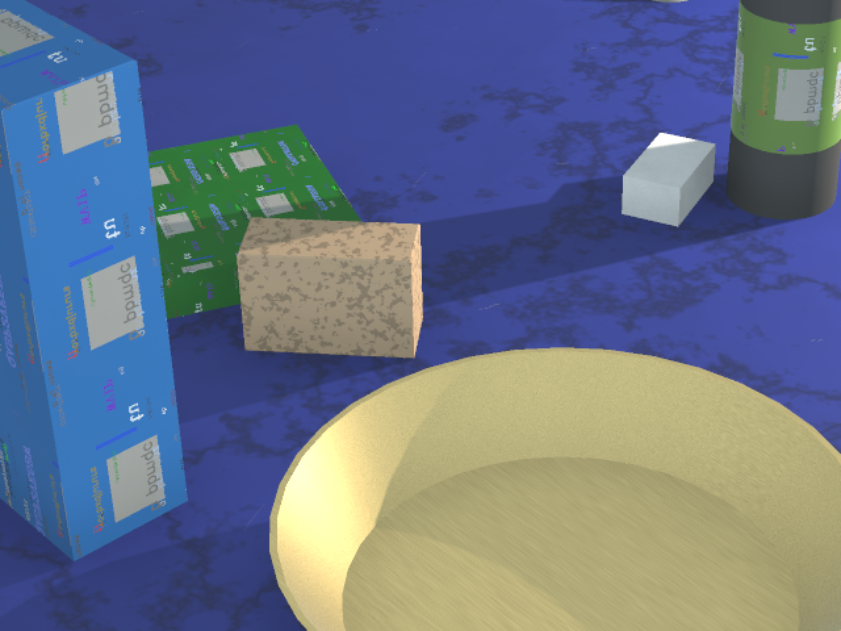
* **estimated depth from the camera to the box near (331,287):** 0.925 meters
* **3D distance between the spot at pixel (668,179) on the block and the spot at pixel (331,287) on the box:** 0.217 meters
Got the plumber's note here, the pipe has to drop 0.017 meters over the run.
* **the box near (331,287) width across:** 0.088 meters
